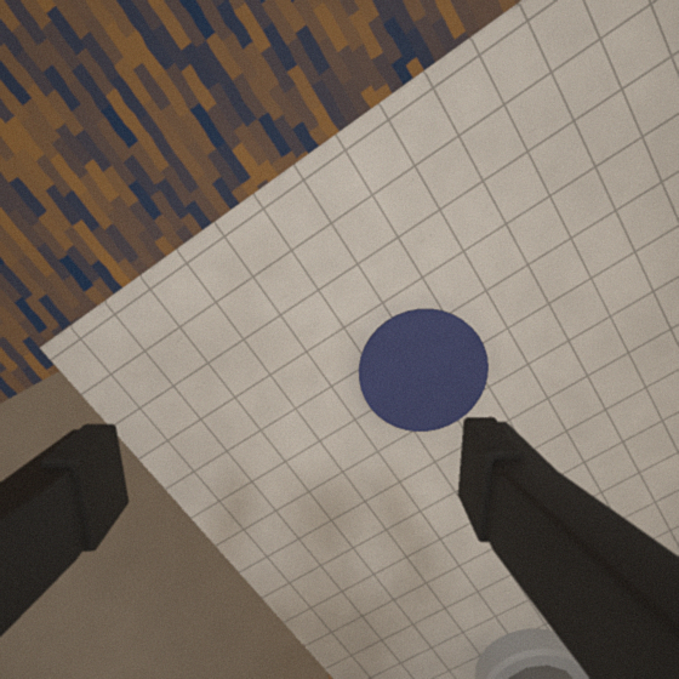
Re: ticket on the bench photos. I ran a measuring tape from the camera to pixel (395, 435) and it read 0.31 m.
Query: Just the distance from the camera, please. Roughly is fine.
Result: 0.31 m
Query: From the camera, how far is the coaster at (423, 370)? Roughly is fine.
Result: 0.29 m
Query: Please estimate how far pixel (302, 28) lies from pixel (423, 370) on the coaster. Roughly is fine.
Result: 0.98 m
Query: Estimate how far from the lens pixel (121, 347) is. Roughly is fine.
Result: 0.29 m
